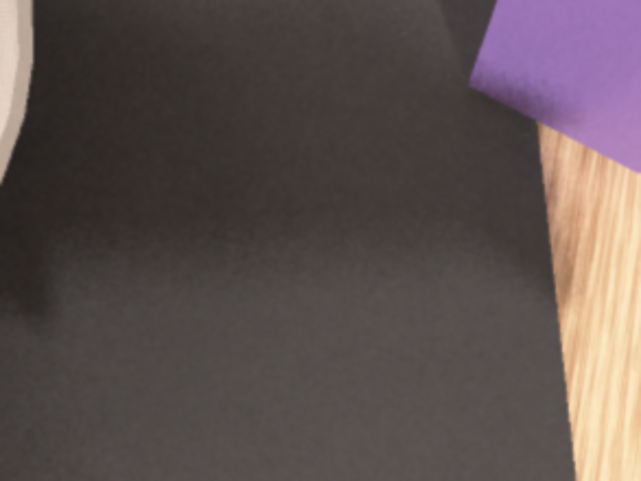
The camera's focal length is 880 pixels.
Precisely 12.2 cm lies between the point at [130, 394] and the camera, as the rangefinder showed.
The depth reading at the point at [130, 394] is 12.2 cm.
